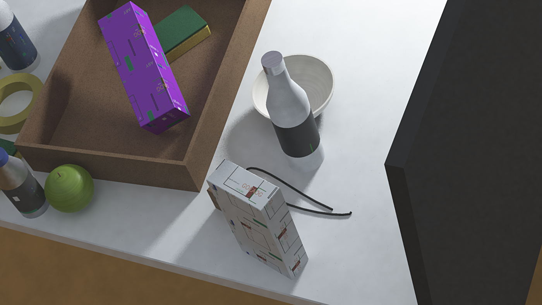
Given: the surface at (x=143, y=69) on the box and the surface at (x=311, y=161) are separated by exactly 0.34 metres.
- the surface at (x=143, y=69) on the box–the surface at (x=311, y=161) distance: 0.34 metres.
